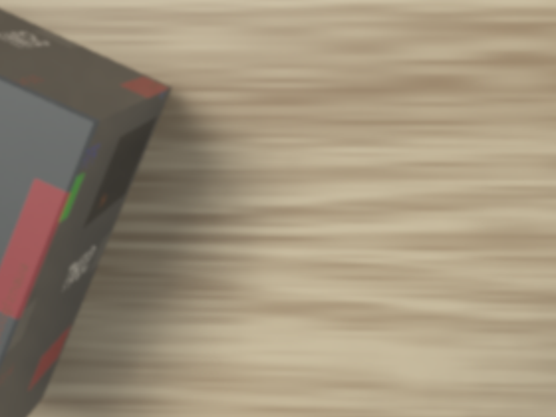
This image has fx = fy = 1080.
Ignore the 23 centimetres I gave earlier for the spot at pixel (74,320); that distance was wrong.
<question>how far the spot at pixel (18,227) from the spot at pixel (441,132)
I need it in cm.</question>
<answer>approx. 12.7 centimetres</answer>
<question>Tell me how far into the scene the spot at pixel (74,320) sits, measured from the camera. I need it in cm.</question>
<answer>approx. 32.1 centimetres</answer>
